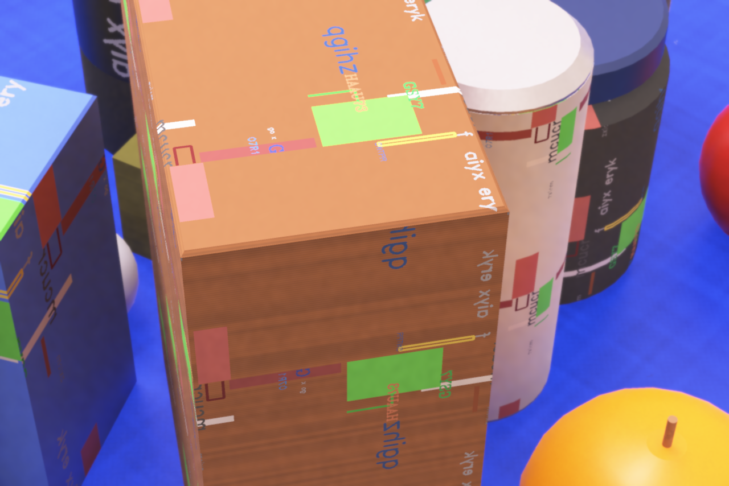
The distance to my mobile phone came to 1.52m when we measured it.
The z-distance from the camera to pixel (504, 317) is 0.45m.
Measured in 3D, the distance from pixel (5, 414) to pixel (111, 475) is 0.06m.
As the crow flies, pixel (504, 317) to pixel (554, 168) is 0.05m.
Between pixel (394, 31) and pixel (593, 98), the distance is 0.17m.
